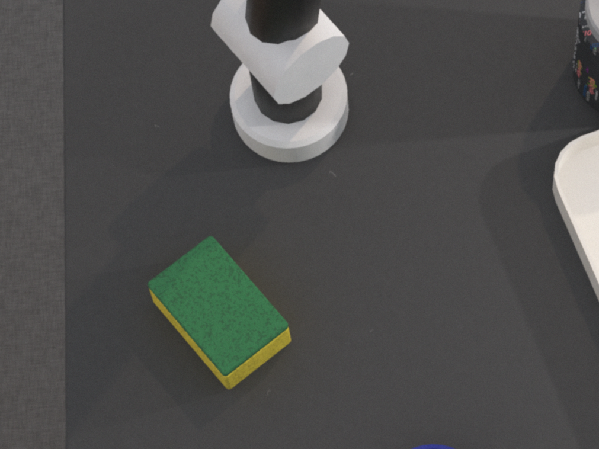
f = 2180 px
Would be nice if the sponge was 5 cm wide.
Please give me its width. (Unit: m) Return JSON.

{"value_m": 0.07}

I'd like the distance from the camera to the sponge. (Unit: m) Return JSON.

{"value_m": 1.63}

